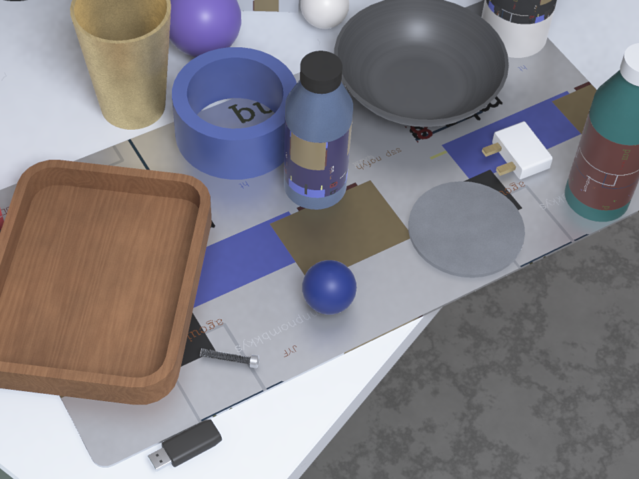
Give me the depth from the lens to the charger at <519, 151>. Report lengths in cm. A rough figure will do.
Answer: Around 99 cm.
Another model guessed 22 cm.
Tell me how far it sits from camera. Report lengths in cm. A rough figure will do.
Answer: The depth is 99 cm.
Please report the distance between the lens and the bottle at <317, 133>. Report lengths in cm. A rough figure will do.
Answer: 89 cm from the camera.
